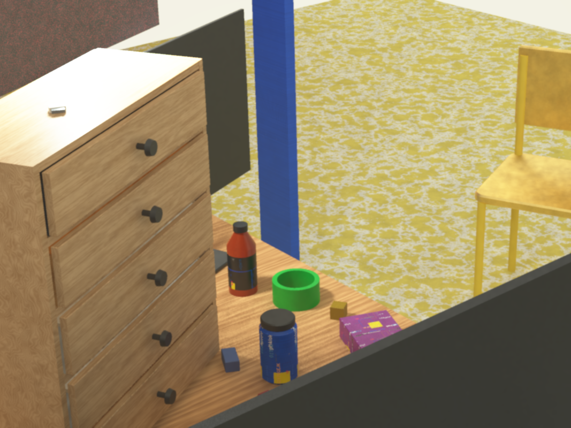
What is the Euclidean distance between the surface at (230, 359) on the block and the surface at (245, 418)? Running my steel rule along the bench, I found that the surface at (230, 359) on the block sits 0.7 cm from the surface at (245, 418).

About 0.7 m, going by the photo. Is 0.7 cm a typo?

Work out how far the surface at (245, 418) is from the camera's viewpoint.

1.46 m.

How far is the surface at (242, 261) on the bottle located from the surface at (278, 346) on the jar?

0.34 m.

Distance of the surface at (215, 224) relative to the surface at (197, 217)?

0.71 m.

